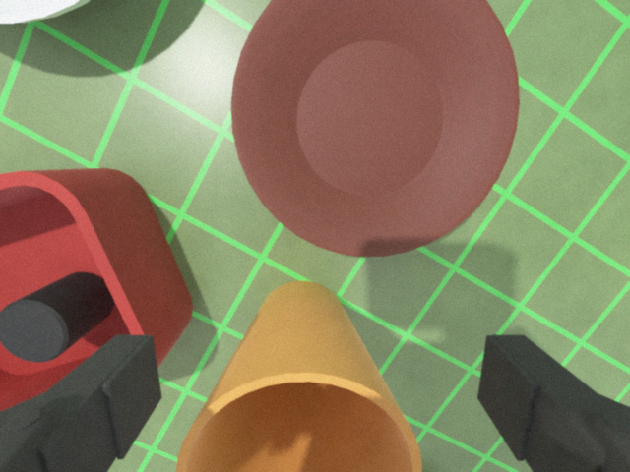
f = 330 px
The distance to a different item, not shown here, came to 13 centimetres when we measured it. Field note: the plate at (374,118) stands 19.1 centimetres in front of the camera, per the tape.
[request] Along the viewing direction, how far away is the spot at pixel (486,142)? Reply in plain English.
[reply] 18.4 centimetres.
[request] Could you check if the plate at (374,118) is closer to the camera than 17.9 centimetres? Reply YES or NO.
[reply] NO
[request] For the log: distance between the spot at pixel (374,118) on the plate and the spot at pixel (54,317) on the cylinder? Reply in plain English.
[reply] It comes to 20.2 centimetres.
